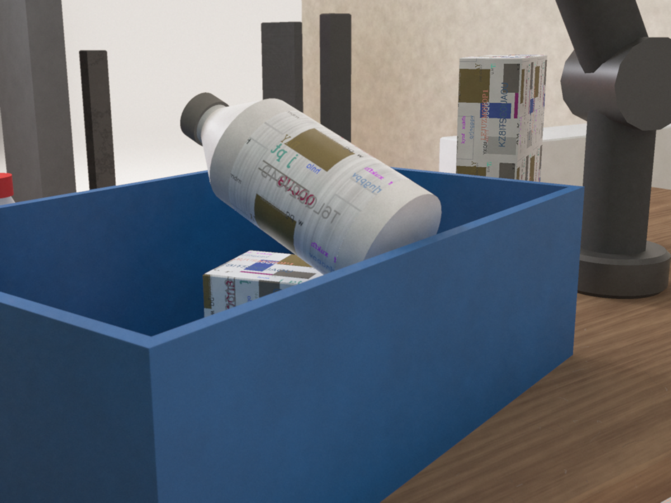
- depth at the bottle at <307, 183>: 43.6 cm
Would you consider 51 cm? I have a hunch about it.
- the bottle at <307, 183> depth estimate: 43.6 cm
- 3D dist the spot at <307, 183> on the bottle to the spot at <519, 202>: 21.1 cm
